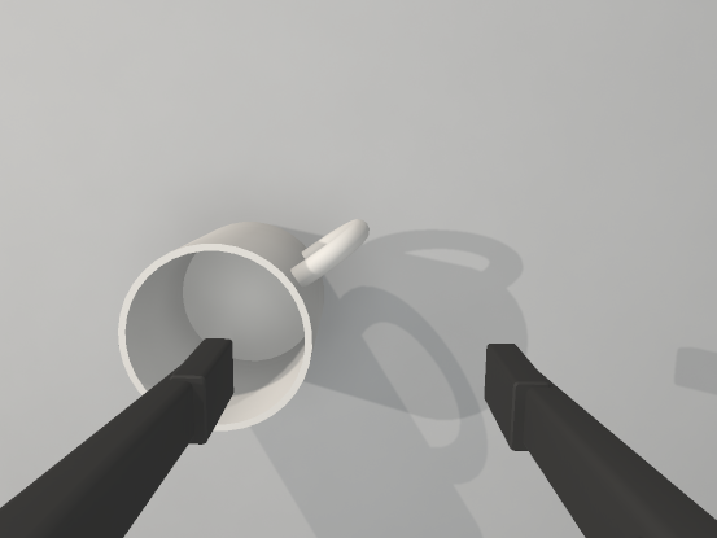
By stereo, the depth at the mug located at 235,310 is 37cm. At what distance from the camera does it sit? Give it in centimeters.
It's 37 centimeters, as stated.
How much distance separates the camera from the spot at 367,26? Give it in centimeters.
The depth is 34.1 centimeters.
